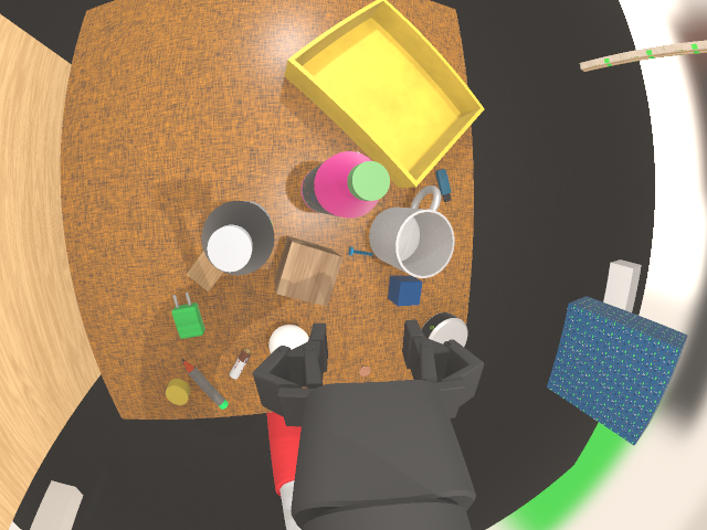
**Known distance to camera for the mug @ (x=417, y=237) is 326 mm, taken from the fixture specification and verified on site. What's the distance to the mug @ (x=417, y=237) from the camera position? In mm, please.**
326 mm

